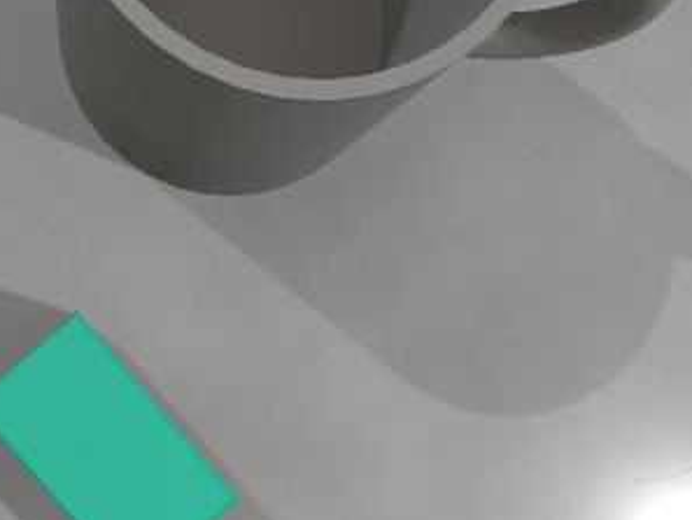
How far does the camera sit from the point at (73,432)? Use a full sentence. The point at (73,432) sits 0.208 m from the camera.
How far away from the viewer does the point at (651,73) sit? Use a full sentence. The camera depth at the point at (651,73) is 0.269 m.
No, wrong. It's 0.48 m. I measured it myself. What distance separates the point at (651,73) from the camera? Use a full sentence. Relative to the camera, the point at (651,73) sits at a depth of 0.48 m.
